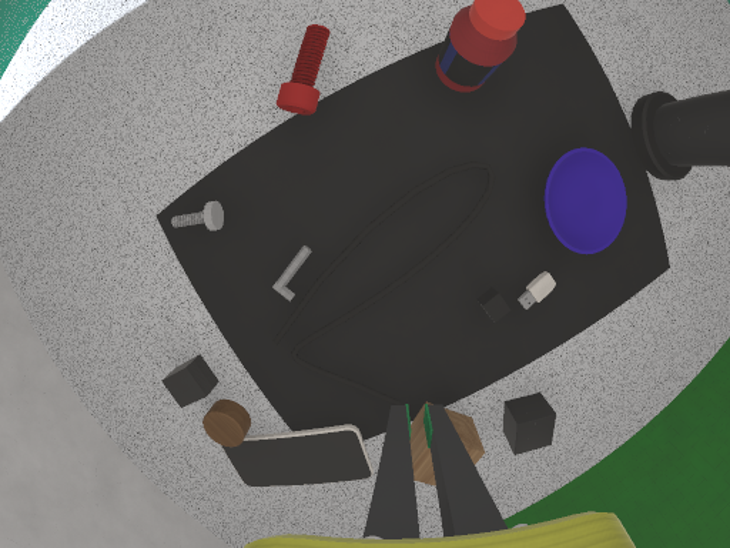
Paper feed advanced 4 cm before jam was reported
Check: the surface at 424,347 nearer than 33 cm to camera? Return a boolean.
true
